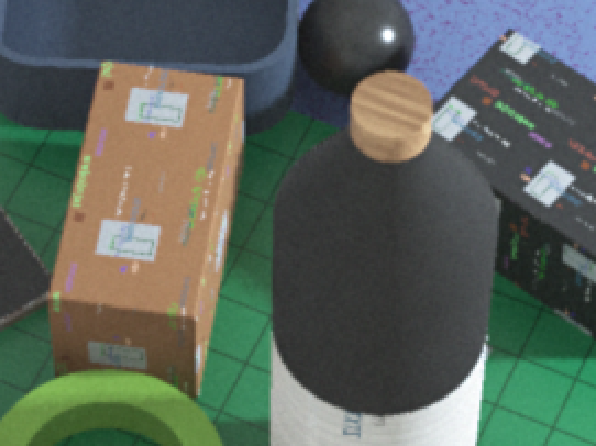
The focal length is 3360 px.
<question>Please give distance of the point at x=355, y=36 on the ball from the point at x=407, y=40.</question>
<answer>Roughly 0.03 metres.</answer>
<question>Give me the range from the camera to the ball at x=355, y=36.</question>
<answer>Roughly 1.58 metres.</answer>
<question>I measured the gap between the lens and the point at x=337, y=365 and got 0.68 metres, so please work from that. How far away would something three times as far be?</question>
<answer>2.04 metres.</answer>
